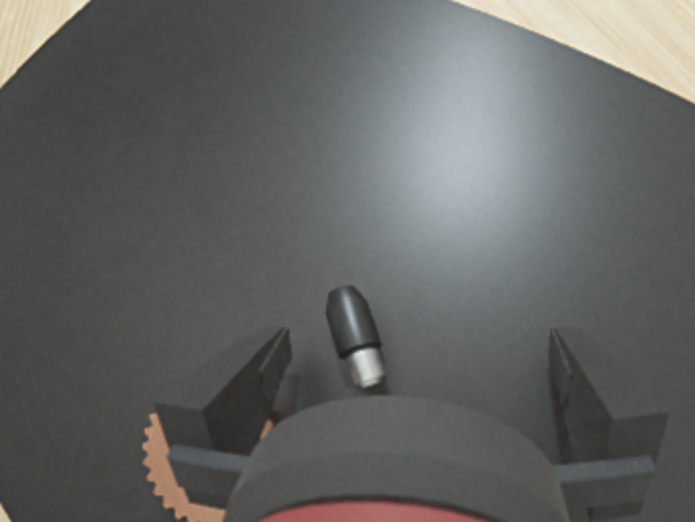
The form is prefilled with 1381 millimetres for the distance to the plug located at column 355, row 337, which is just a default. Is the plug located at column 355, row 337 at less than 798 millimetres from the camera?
Yes.

